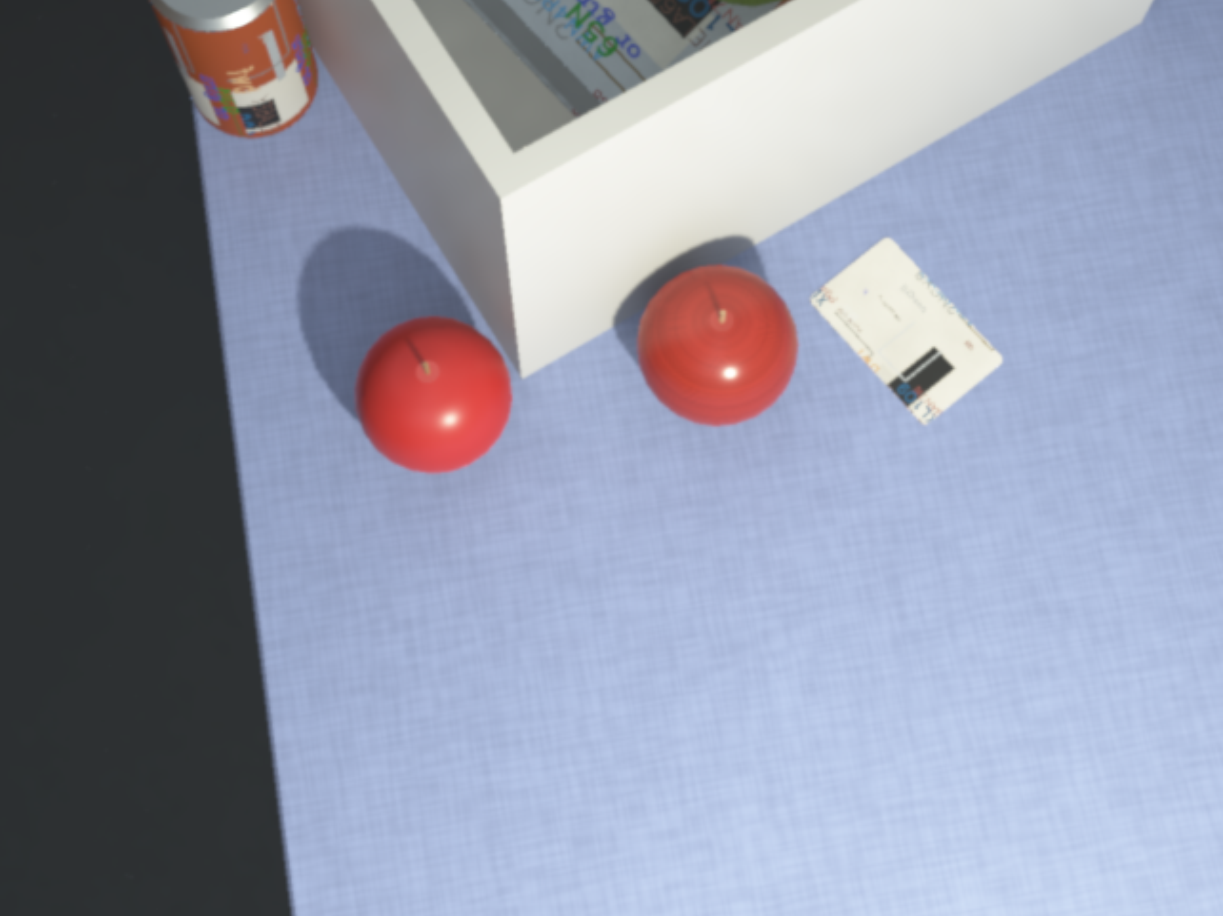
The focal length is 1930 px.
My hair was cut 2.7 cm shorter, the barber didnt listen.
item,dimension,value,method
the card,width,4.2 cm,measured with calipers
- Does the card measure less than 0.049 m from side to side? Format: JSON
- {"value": true}
